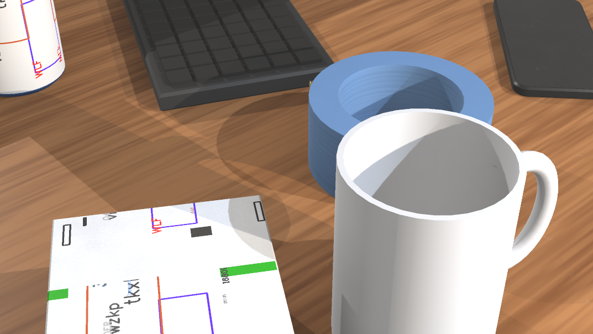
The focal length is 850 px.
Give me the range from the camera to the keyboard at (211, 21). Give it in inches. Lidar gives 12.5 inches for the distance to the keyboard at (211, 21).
12.5 inches

